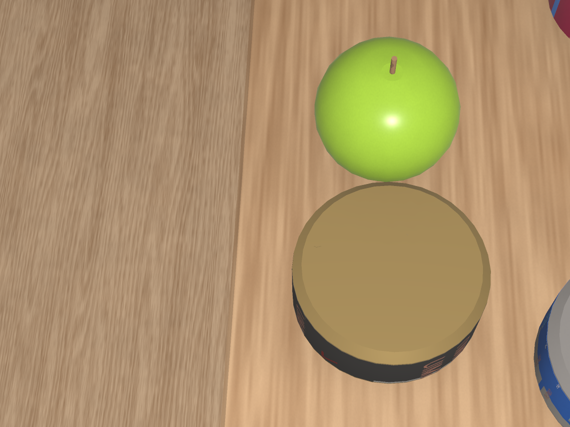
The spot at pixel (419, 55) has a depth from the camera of 44.4 cm.
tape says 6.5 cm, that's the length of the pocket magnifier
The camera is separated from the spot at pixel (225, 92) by 142.7 cm.
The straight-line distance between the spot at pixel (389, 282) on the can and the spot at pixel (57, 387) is 89.8 cm.
